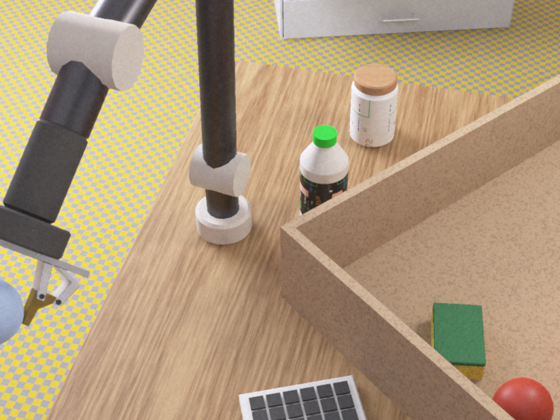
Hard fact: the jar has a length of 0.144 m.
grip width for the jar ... 0.078 m
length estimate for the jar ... 0.144 m
